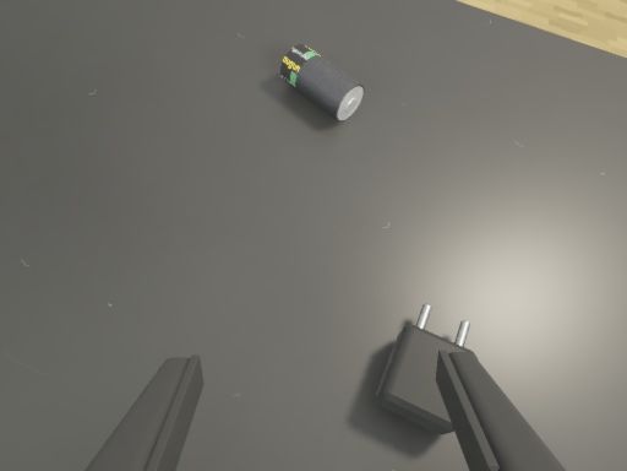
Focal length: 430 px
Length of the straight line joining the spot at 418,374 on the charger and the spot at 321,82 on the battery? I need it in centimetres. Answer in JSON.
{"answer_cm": 17.5}

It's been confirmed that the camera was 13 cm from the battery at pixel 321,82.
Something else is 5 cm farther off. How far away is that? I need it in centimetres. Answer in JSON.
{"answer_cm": 18}

